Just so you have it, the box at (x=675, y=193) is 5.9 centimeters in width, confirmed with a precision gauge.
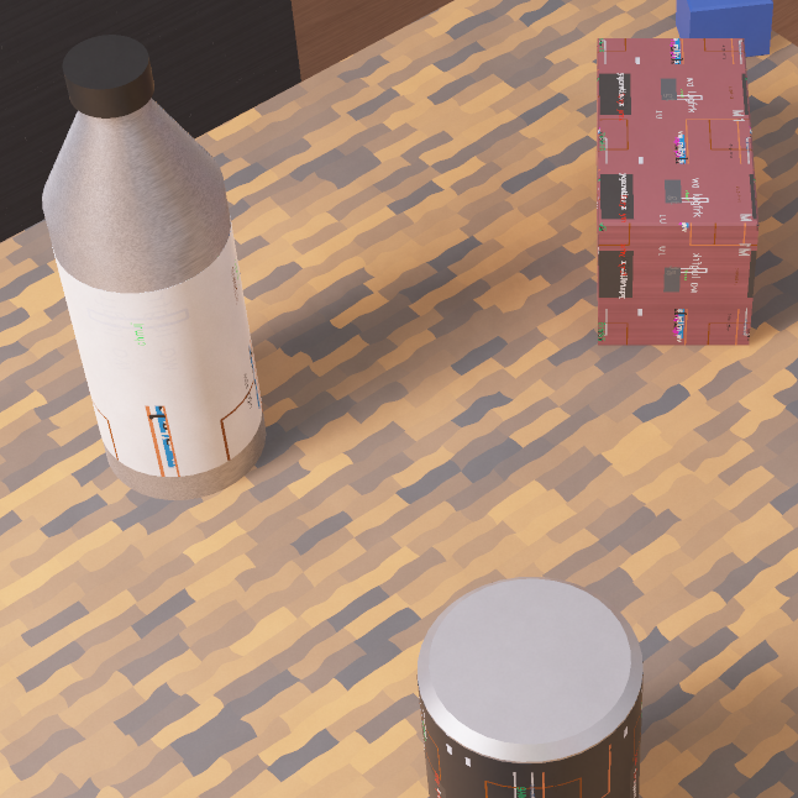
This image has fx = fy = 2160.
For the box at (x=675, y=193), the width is 5.9 centimeters.
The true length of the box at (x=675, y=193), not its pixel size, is 12.5 centimeters.
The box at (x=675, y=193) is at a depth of 80.6 centimeters.
